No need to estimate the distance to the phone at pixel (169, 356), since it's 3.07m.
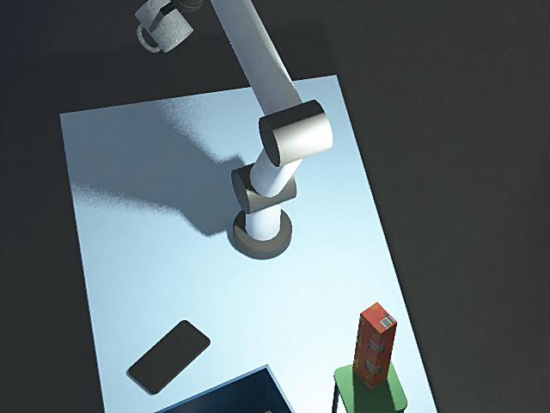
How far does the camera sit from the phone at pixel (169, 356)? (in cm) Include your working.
Distance ~ 307.0 cm, as given
There's nothing to calculate: the depth is 307.0 cm.
